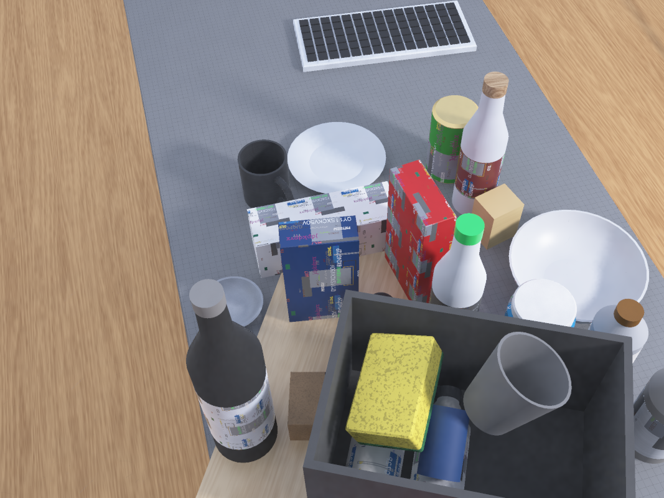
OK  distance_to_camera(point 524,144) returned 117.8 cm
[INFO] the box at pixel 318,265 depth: 89.7 cm.
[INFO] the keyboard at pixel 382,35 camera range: 131.5 cm.
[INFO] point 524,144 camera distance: 117.8 cm.
